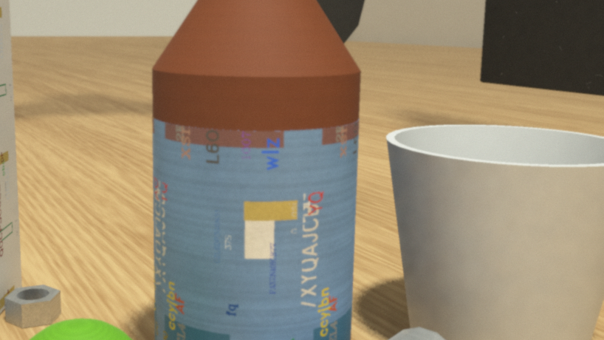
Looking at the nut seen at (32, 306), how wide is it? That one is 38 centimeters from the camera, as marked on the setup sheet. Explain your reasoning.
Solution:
Distance from the camera ≈ 38.0 cm (as stated)
Endpoints: (5, 309), (60, 303)
Size in pixels = √((60 − 5)² + (309 − 303)²) = 55 px
Focal length ≈ 730 px
Actual size = distance from the camera × size in pixels ÷ focal length = 38.0 × 55 ÷ 730 = 2.9 cm
